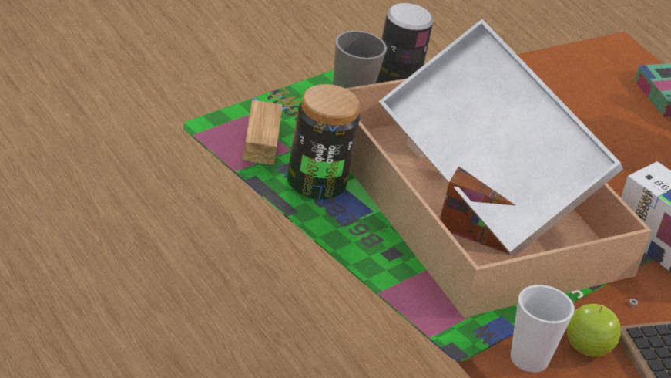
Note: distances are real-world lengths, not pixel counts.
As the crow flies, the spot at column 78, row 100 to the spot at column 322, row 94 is 148 cm.
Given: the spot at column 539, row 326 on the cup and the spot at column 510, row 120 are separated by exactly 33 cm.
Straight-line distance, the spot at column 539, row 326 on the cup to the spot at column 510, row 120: 33 cm.
